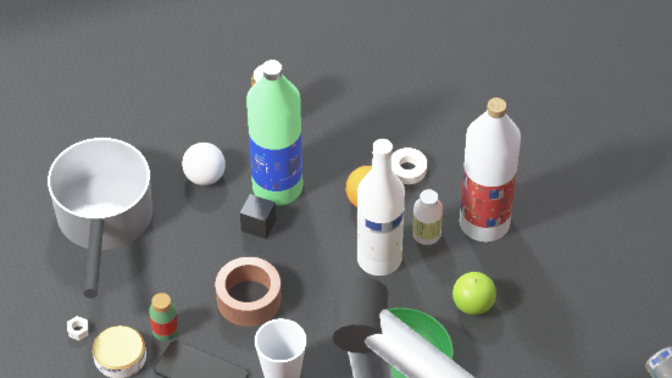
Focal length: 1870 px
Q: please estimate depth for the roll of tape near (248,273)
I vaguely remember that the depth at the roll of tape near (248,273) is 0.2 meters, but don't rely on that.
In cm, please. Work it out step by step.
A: Real span: about 10.4 cm
Opposite edges: (216, 292), (279, 292)
Span in the image = 279 - 216 = 63 px
Distance = focal length * real span / span in the image = 1870 * 10.4 / 63 = 308.7 cm
